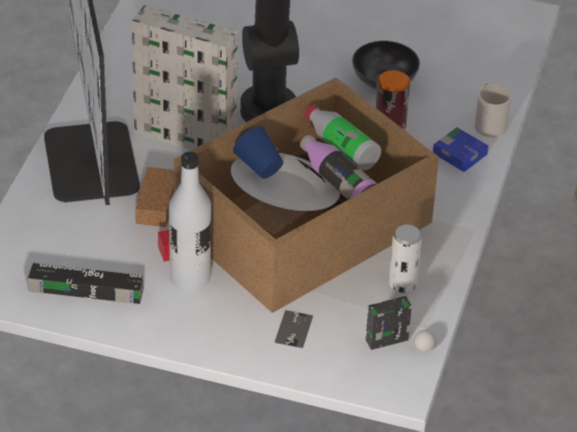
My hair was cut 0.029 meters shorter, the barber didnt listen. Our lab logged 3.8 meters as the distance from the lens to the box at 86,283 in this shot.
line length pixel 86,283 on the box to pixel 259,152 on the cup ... 0.4 meters
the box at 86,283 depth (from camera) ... 3.8 meters
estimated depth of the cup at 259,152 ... 3.9 meters
